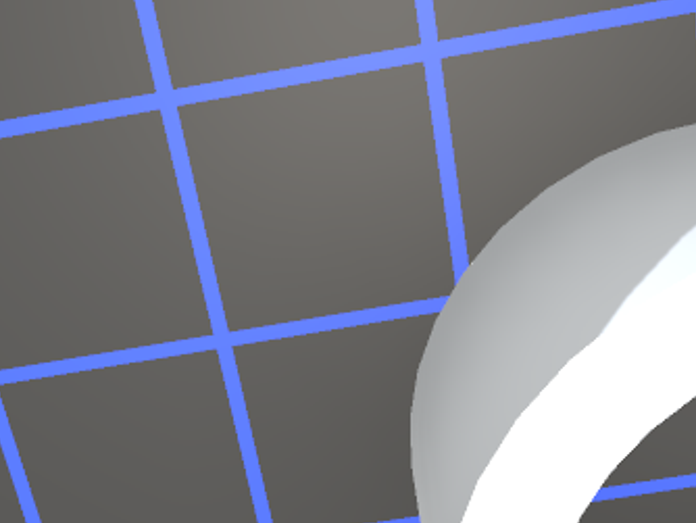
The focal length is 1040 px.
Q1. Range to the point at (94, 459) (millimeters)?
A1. 171

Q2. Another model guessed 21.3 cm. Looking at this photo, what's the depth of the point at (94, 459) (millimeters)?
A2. 171

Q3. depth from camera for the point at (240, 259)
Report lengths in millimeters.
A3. 160

